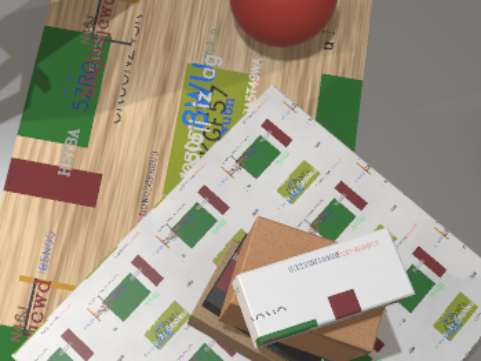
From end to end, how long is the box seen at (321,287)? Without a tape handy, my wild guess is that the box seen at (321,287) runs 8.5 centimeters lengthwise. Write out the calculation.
Depth ~ 36.5 cm
Edges: (243, 312), (400, 261)
Size in pixels = sqrt((400 - 243)**2 + (312 - 261)**2) = 165 px
Focal length ~ 860 px
Real size = depth * size in pixels / focal length = 36.5 * 165 / 860 = 7.0 cm
